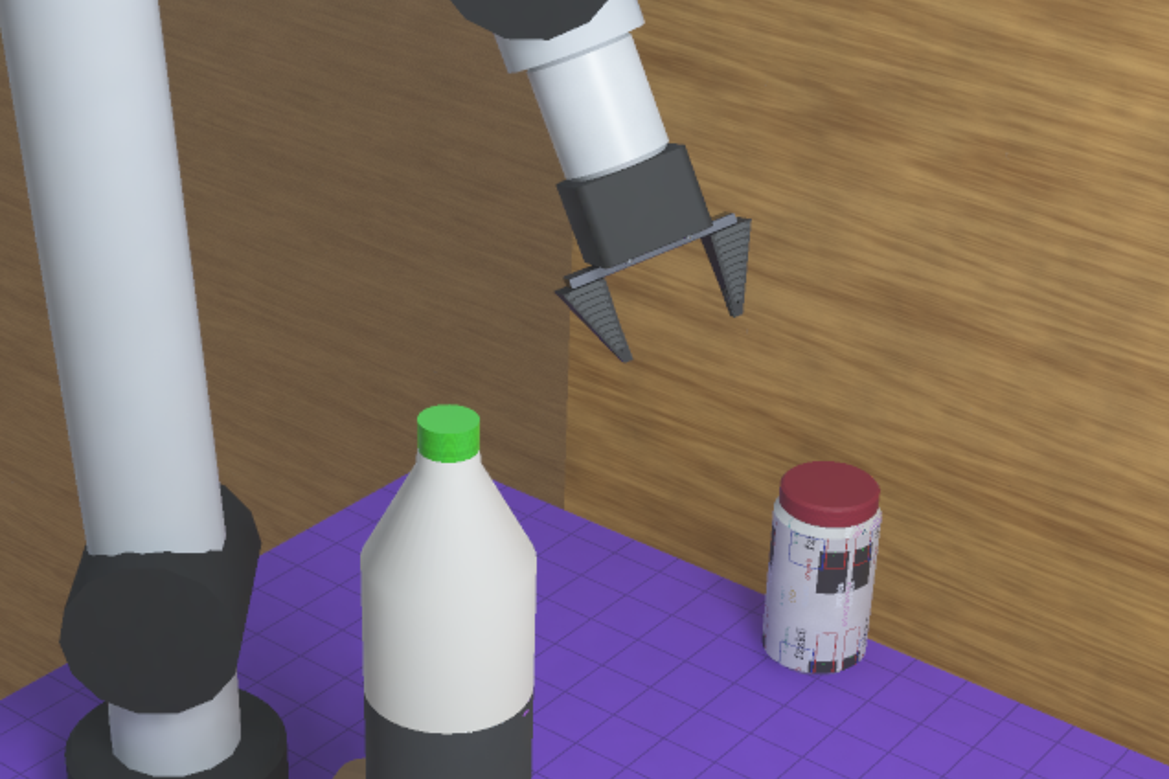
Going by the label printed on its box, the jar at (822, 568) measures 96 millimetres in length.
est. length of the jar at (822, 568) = 96 millimetres
